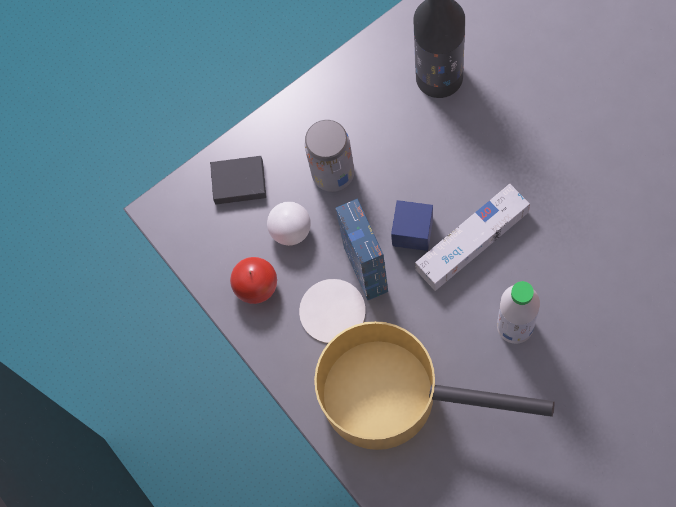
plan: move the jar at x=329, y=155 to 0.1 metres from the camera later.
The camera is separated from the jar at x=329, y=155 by 1.88 metres.
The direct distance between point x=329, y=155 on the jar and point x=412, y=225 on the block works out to 0.16 metres.
